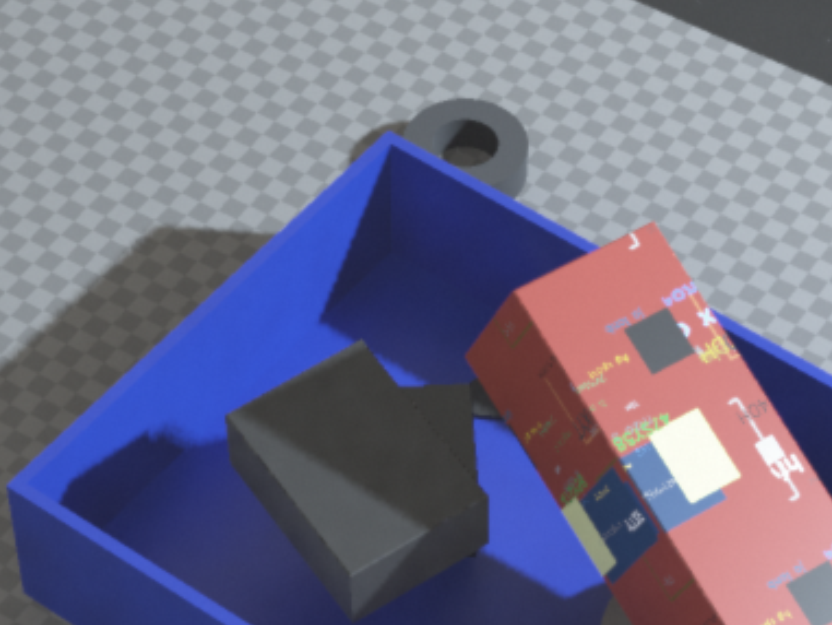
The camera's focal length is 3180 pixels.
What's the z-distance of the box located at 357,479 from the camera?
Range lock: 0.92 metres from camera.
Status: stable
0.92 metres
